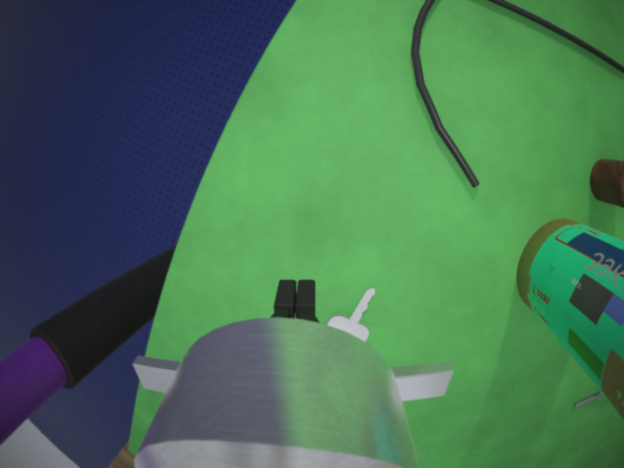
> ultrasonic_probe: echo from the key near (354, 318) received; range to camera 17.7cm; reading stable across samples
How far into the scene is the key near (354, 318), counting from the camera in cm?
17.7cm.
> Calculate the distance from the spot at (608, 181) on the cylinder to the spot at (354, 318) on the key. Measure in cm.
18.1cm.
